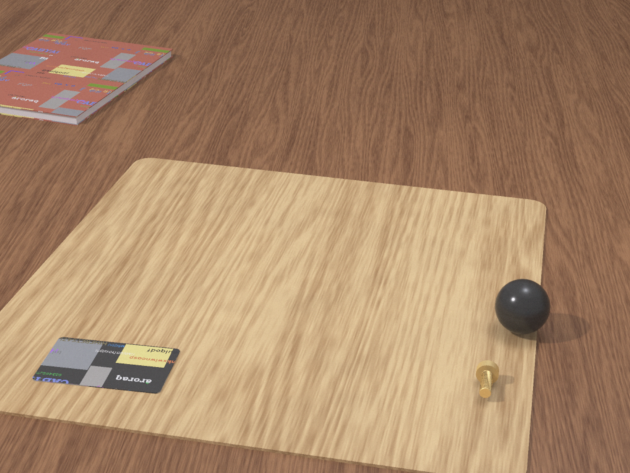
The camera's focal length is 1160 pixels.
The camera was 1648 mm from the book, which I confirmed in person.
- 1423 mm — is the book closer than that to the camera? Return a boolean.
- False
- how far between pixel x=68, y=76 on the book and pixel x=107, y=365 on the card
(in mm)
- Approximately 742 mm
